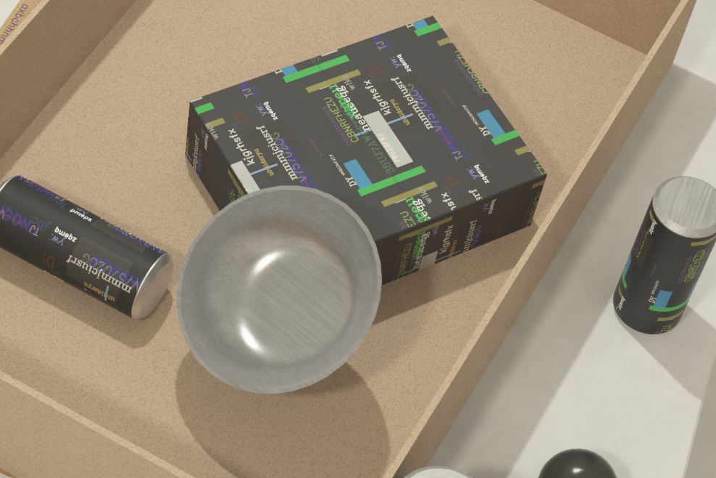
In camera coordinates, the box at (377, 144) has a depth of 1.5 metres.
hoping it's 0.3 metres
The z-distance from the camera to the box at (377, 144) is 1.5 metres.
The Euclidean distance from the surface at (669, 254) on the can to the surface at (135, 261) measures 0.4 metres.
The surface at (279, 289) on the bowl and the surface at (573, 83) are 0.4 metres apart.
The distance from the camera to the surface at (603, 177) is 1.6 metres.
